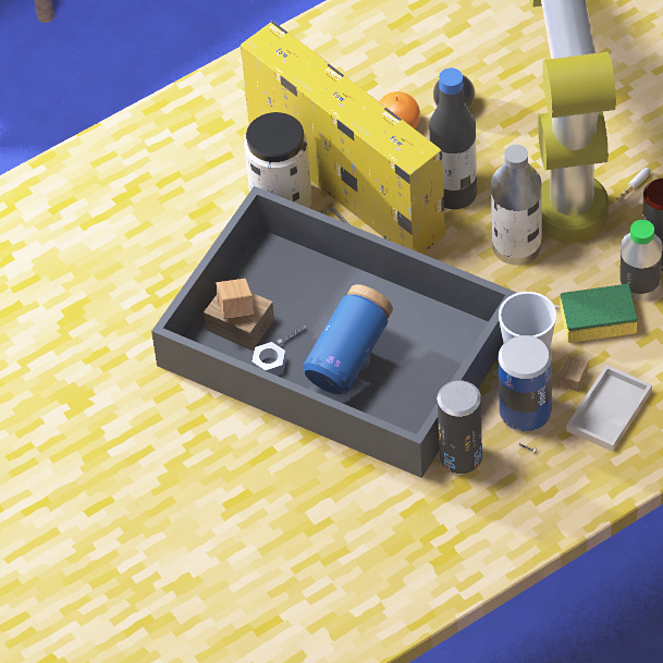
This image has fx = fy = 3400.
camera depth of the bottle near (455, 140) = 4.34 m
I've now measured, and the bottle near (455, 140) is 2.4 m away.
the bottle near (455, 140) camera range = 2.4 m
